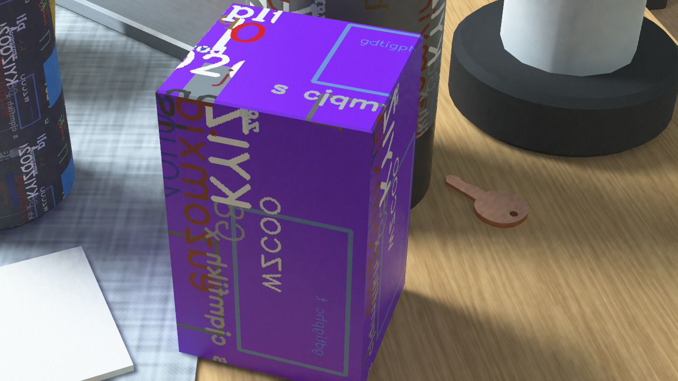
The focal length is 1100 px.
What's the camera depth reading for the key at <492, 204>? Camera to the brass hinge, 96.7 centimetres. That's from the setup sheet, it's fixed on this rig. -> 51.6 centimetres
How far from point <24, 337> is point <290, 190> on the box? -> 14 centimetres
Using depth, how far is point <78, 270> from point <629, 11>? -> 29 centimetres
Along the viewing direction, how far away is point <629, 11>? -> 53.8 centimetres
